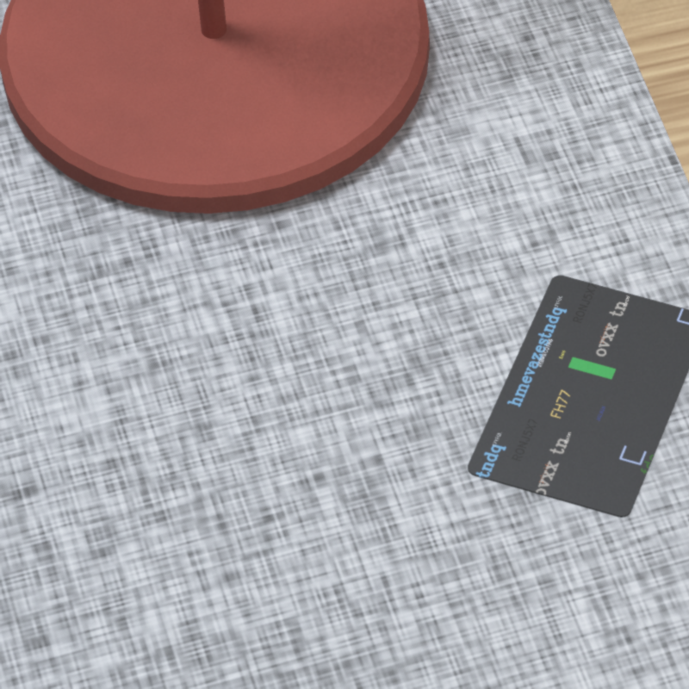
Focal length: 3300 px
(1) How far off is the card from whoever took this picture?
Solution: 105.6 centimetres
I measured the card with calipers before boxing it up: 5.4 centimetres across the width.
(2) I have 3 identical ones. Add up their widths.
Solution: 16.2 centimetres
